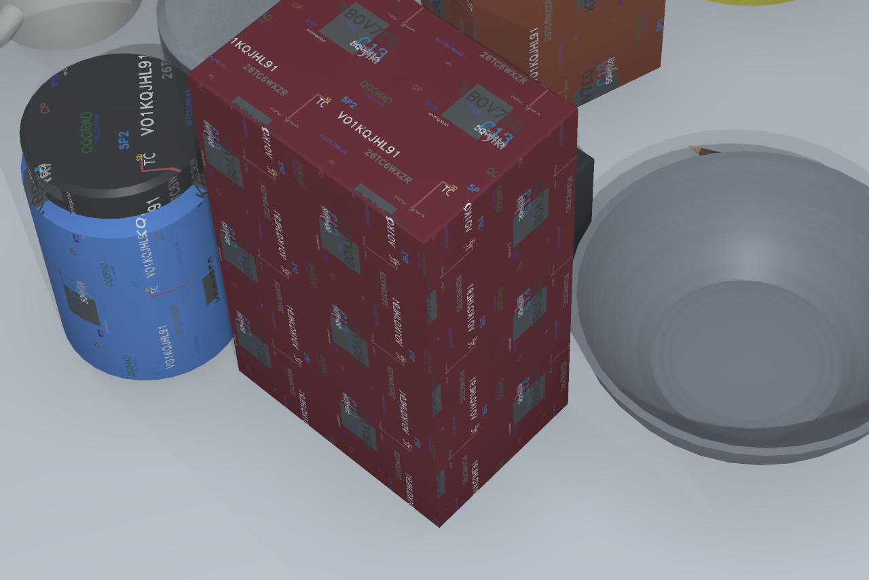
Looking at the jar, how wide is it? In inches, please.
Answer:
2.4 inches
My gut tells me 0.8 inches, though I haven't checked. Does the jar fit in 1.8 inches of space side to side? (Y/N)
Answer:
N
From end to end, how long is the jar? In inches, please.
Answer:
4.8 inches
